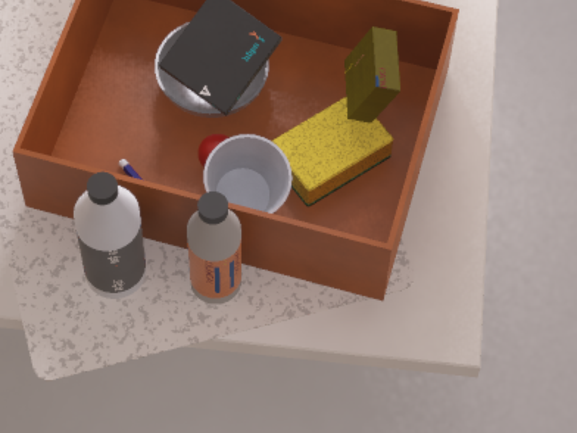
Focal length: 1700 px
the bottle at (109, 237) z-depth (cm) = 168
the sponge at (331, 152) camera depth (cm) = 183
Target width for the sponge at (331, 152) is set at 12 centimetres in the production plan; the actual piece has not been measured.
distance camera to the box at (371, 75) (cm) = 179
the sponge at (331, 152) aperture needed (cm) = 11
